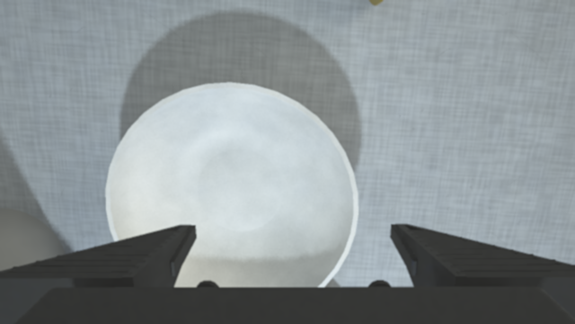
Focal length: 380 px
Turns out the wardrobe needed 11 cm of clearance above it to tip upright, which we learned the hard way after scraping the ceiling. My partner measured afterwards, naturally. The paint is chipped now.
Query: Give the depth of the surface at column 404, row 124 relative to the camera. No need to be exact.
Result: 27 cm
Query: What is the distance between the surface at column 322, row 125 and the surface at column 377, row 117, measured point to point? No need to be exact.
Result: 6 cm
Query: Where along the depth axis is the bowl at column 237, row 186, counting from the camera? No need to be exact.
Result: 28 cm
